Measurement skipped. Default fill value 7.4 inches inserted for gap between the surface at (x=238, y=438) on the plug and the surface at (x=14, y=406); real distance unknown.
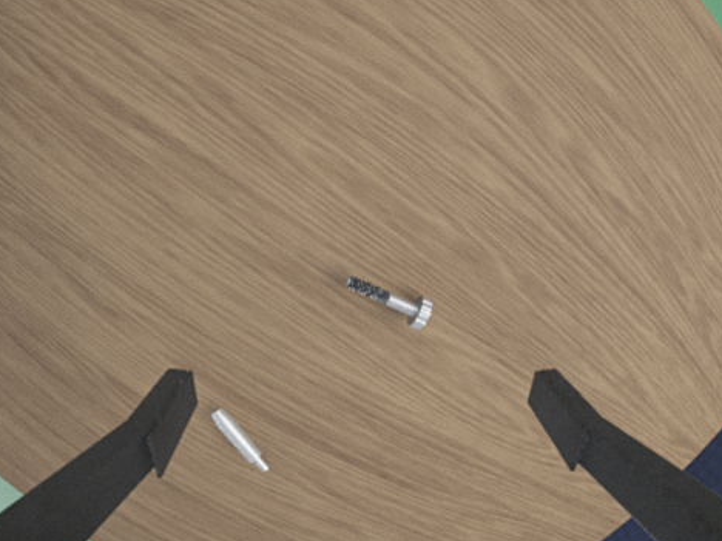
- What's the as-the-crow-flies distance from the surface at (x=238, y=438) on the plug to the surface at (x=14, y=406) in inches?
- 6.9 inches
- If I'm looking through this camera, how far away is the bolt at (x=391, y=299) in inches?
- 6.5 inches
